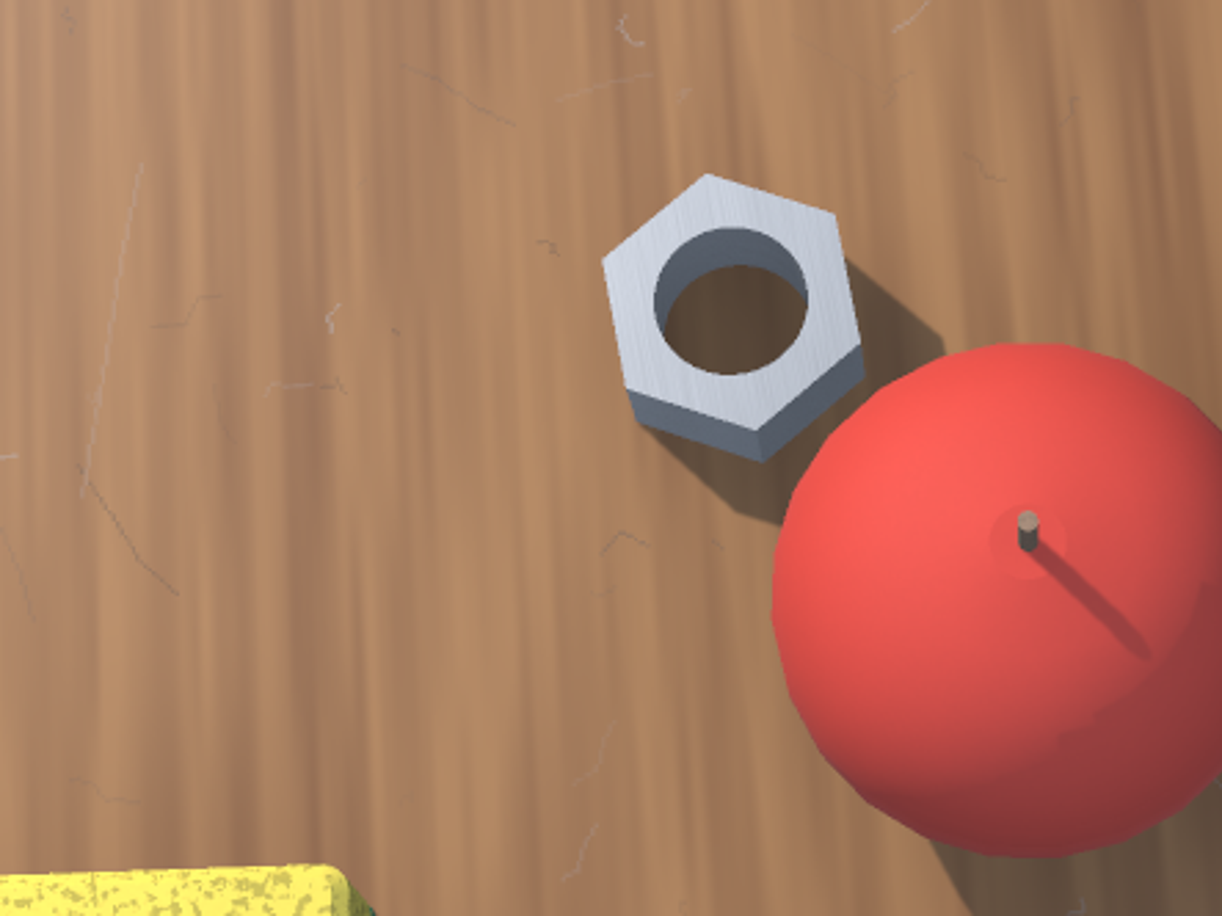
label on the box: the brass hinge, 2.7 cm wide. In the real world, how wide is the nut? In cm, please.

3.2 centimeters

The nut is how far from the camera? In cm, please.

60.5 centimeters

